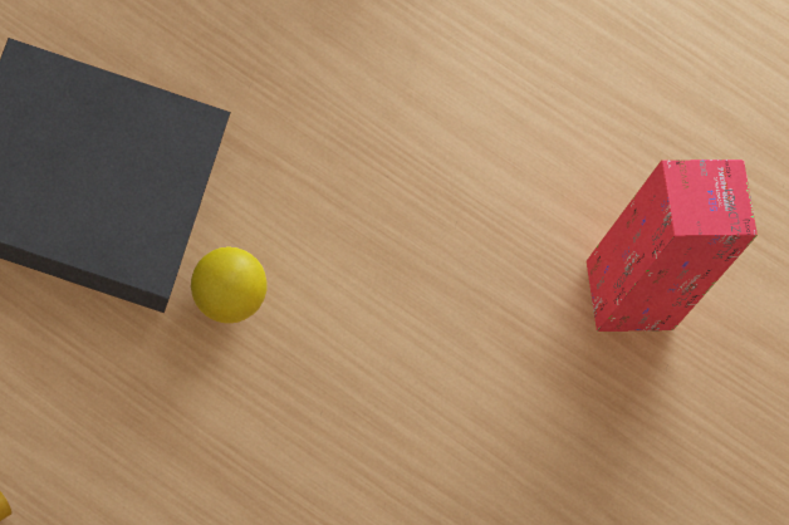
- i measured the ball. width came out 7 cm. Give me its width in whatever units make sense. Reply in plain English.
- The physical width of the ball comes out to 7 cm.
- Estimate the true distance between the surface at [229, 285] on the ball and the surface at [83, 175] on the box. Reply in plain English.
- The distance from the surface at [229, 285] on the ball to the surface at [83, 175] on the box is 18 cm.
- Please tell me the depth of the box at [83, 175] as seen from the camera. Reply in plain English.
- The range from the camera to the box at [83, 175] is 232 cm.
